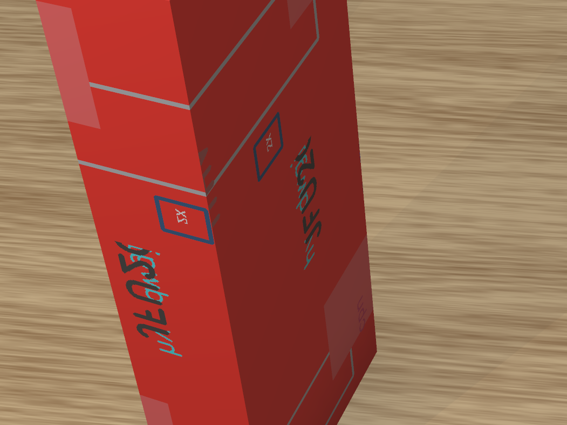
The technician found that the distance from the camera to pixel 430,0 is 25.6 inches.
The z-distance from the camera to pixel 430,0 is 25.6 inches.
